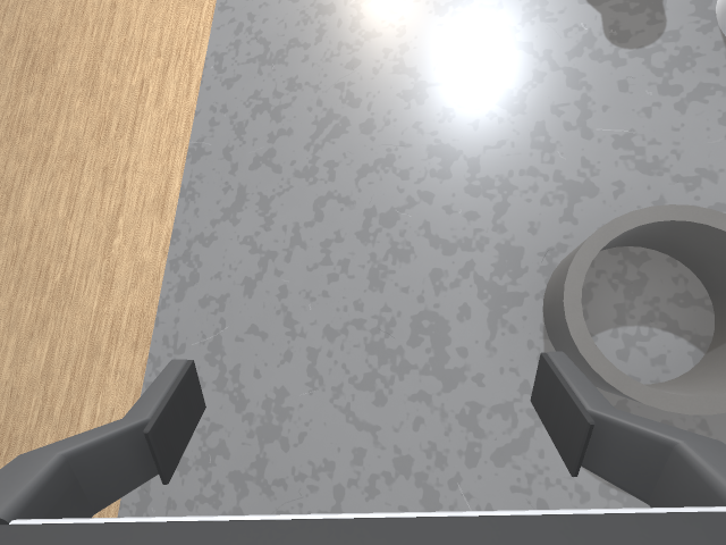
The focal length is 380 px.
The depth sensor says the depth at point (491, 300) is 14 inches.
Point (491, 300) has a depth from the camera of 14 inches.
